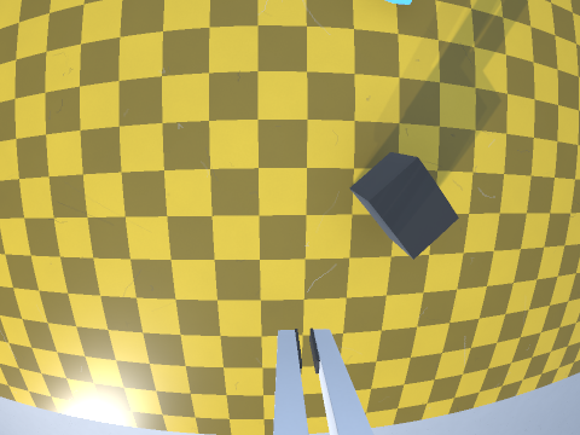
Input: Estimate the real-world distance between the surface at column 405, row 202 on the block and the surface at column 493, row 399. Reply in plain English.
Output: Around 19.6 cm.
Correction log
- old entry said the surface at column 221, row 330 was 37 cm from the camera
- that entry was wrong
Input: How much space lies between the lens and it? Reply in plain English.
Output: That's 17.2 cm.
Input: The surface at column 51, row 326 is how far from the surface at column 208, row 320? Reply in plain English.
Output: Roughly 10.2 cm.
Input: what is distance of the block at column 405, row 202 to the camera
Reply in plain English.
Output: I'd estimate 12.9 cm.
